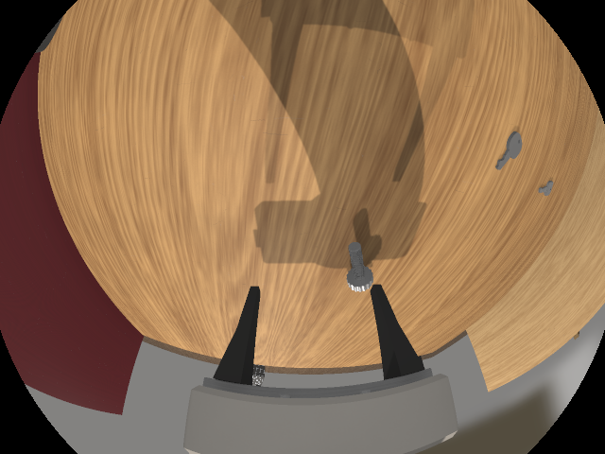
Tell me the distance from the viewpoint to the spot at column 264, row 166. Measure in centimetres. 11.9 cm
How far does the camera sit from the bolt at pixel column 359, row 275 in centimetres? 15.8 cm
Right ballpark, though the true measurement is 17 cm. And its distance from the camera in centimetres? 17 cm
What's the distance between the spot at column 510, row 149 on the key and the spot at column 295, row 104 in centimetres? 20.5 cm
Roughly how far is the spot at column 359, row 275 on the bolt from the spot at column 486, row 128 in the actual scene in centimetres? 17.8 cm
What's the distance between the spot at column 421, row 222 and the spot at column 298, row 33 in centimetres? 17.5 cm
